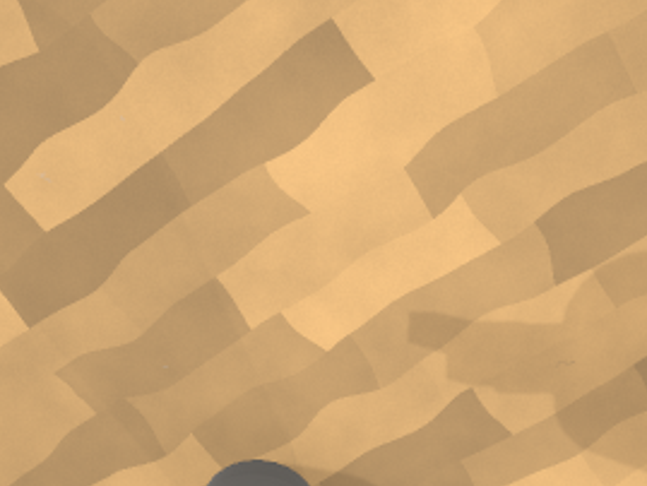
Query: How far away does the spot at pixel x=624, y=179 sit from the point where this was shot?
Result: roughly 0.261 m
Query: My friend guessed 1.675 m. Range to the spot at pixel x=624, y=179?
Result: roughly 0.261 m
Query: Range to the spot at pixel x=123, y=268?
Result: roughly 0.282 m
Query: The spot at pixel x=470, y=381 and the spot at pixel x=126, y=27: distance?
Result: roughly 0.164 m
